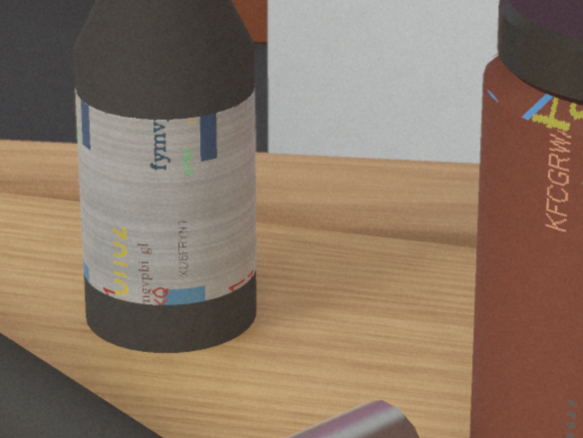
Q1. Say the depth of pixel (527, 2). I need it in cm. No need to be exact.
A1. 49 cm

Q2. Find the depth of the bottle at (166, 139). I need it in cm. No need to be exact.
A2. 58 cm

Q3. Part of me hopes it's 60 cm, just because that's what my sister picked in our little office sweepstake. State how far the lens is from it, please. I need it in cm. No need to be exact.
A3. 58 cm

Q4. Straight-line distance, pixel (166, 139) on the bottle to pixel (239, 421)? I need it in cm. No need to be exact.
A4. 8 cm

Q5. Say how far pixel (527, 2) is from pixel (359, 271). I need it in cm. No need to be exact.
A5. 18 cm

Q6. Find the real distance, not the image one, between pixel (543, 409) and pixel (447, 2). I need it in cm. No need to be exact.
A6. 115 cm

